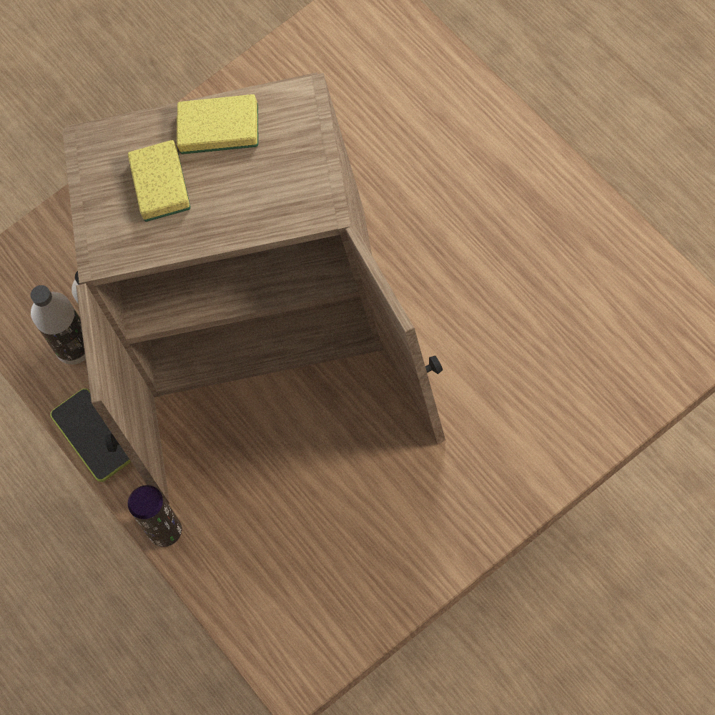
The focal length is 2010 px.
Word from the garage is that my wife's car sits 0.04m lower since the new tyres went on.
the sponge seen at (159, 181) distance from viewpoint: 2.8m
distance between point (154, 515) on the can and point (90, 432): 0.26m
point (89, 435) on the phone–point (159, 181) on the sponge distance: 0.52m
